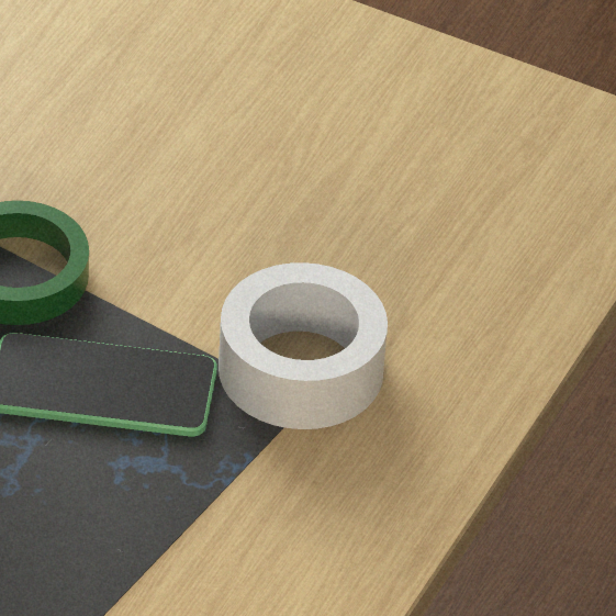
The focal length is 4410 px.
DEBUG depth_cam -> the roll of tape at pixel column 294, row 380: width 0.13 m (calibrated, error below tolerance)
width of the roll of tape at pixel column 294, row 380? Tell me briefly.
0.13 m
